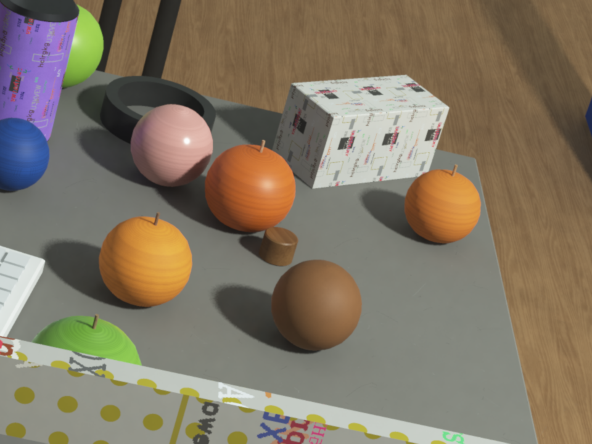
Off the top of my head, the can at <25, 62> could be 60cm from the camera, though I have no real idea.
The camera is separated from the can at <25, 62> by 169cm.
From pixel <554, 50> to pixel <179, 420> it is 294cm.
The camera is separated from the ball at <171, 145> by 170cm.
